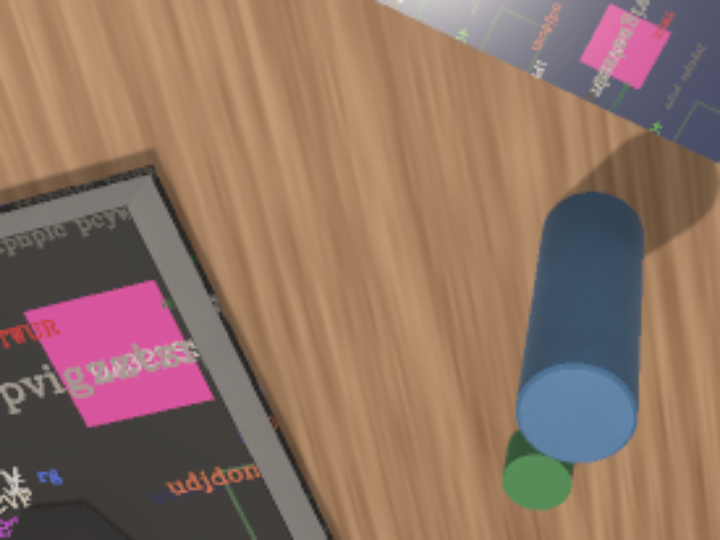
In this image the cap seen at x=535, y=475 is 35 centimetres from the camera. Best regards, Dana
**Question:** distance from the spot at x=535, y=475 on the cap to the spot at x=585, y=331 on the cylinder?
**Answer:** 8.2 centimetres.

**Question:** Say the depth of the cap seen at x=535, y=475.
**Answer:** 35 centimetres.

